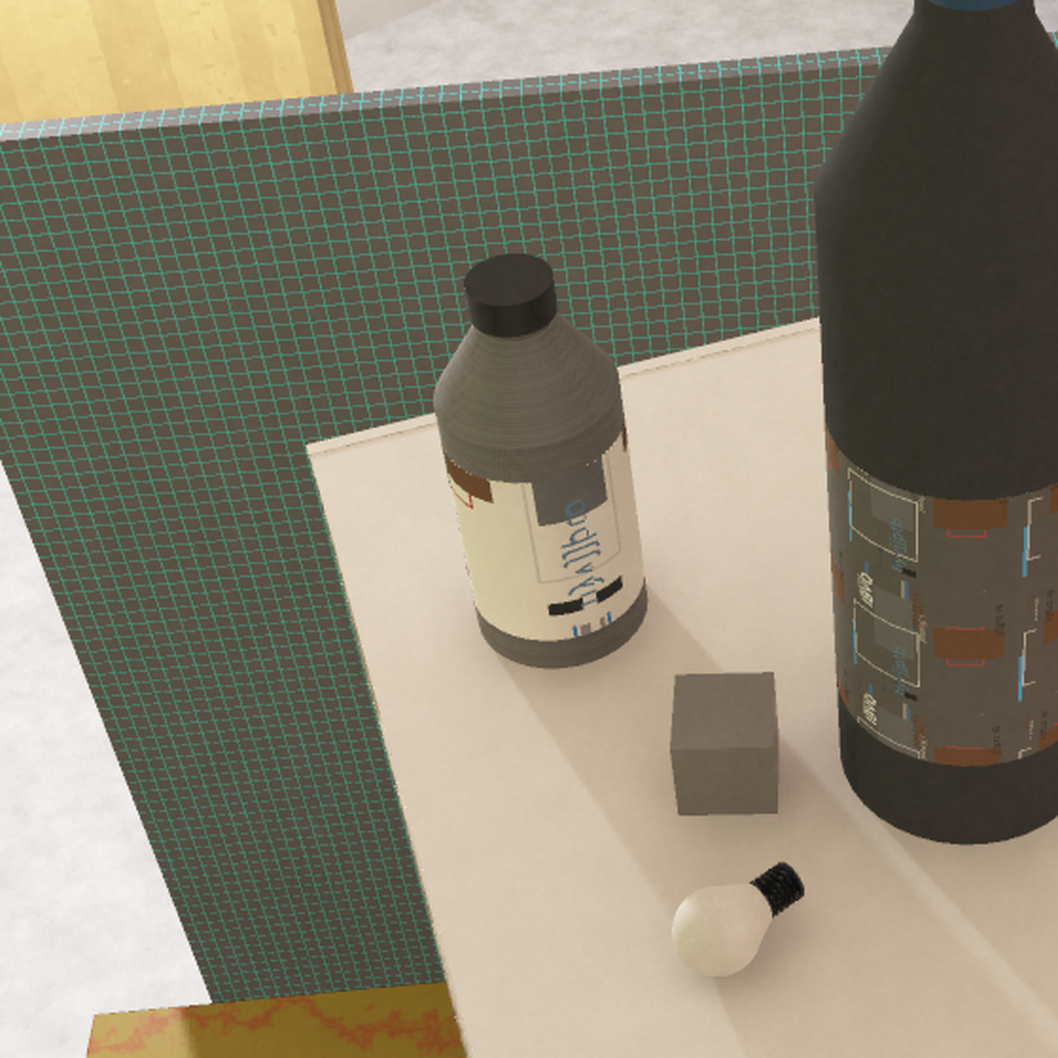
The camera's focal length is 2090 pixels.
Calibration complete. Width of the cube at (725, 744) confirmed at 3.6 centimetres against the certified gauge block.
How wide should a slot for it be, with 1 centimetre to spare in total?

4.6 centimetres

